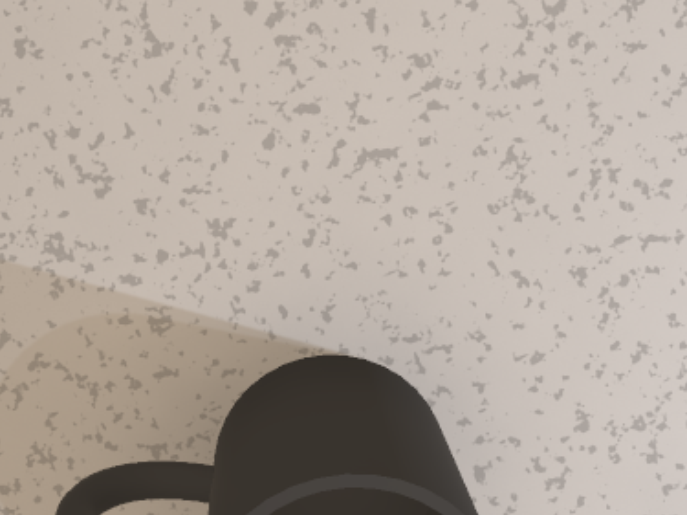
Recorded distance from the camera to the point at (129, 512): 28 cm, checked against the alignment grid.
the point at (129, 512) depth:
28 cm
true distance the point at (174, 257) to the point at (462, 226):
7.1 cm
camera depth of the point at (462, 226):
27 cm
